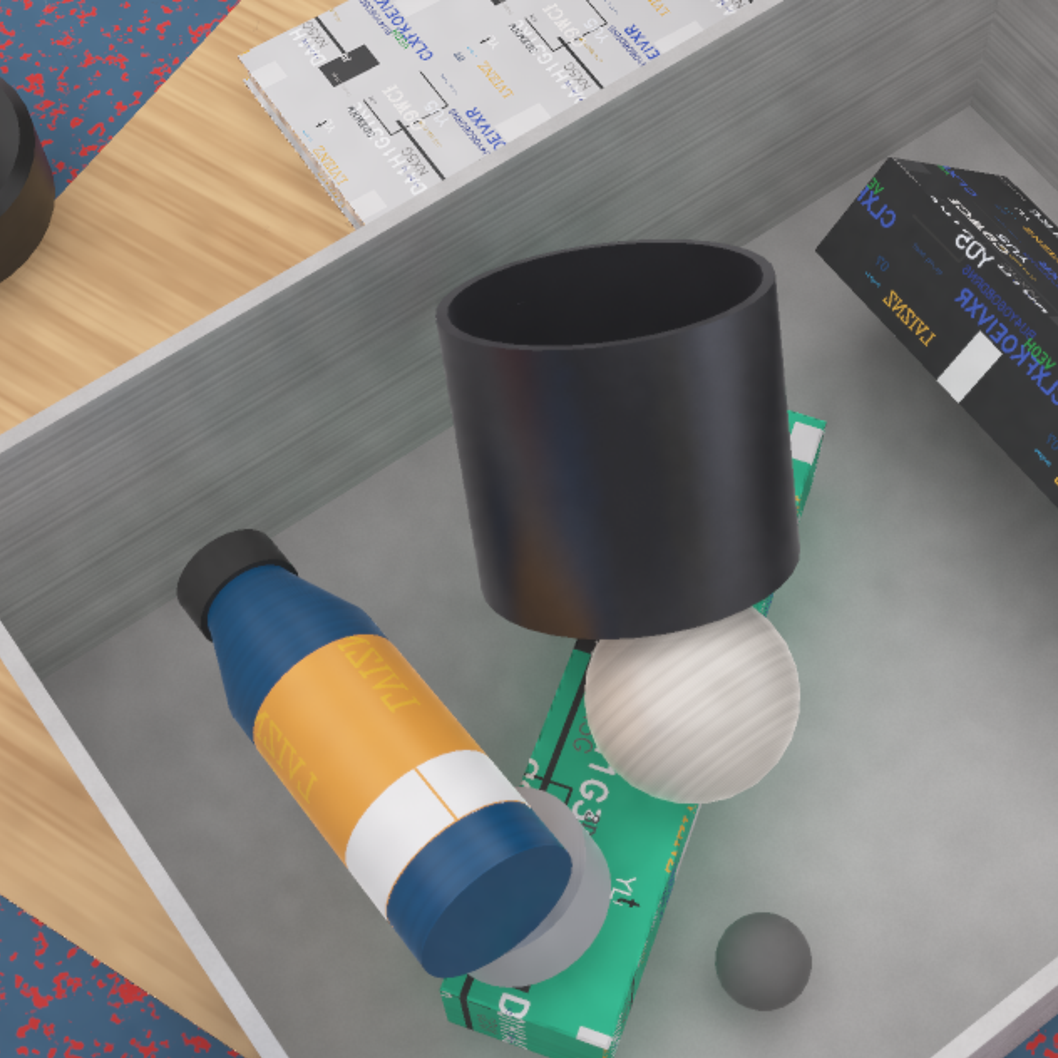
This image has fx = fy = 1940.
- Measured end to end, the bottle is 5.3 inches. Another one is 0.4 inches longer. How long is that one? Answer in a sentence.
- Going by the figure you gave, it's 5.7 inches.
